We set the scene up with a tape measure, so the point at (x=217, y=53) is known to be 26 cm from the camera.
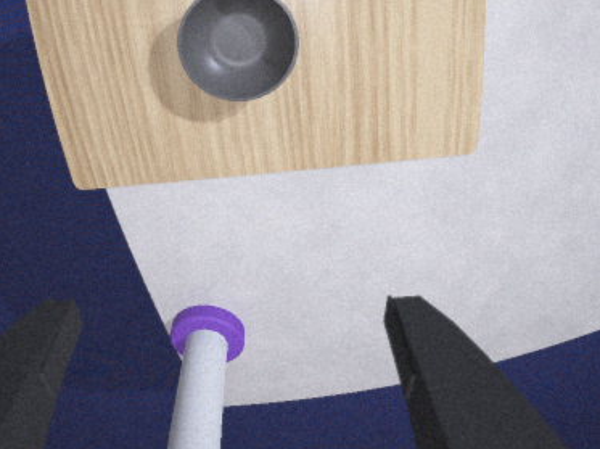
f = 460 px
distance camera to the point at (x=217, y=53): 26 cm
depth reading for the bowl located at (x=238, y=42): 26 cm
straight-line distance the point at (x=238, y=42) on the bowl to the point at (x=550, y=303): 38 cm
